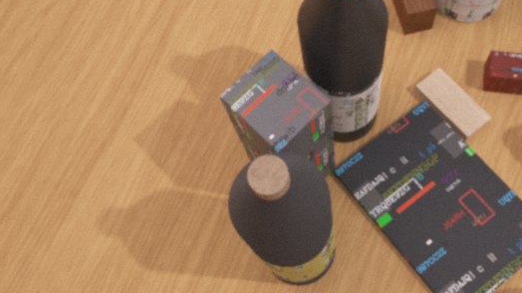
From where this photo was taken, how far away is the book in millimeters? Maybe 689 millimetres.
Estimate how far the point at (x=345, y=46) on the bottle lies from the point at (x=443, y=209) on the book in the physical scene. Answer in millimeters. Just about 275 millimetres.
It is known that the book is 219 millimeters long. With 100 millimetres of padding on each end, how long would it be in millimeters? That comes to 419 millimetres.
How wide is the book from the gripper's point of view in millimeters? 151 millimetres wide.
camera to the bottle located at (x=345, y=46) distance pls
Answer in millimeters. 534 millimetres.
